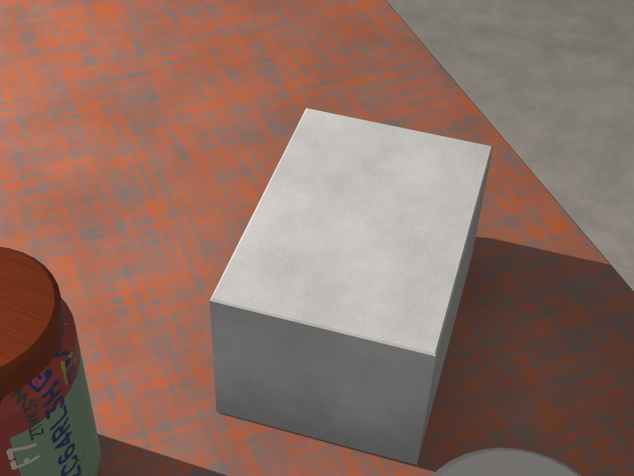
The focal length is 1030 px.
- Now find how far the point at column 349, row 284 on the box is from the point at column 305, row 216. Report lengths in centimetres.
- 4.5 cm
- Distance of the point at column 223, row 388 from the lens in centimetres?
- 46.3 cm
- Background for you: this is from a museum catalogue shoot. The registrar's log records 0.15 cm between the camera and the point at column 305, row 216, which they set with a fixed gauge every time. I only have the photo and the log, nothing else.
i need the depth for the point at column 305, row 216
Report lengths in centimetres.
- 0.15 cm can't be right. It looks like about 46 cm.
